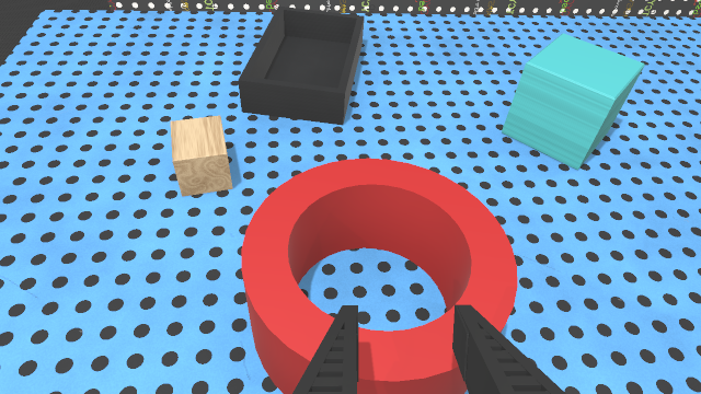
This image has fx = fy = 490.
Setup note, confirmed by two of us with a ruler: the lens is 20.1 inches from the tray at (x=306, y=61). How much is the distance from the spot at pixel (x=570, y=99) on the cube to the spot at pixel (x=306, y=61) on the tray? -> 10.3 inches.
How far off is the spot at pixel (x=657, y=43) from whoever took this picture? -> 23.5 inches.
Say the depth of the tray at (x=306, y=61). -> 20.1 inches.
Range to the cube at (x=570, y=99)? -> 15.3 inches.
